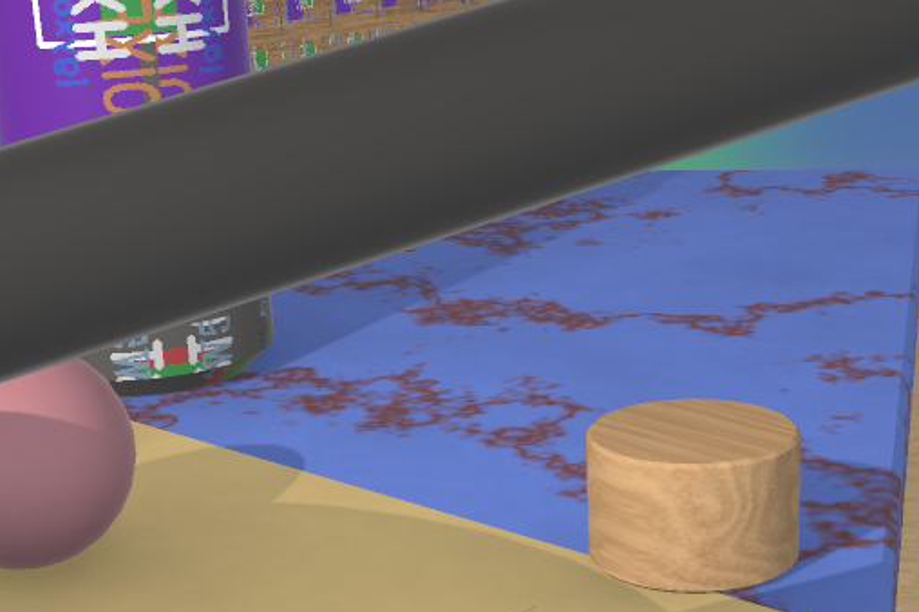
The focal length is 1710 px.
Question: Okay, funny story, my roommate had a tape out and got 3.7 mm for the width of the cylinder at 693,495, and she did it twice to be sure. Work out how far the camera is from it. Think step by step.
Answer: 3.7 mm can't be right, so I'll go by the picture.
True size: about 3.7 cm
Edges: (588, 496), (798, 496)
Size in the image = 798 - 588 = 210 px
Depth = focal length * true size / size in the image = 1710 * 3.7 / 210 = 30.1 cm
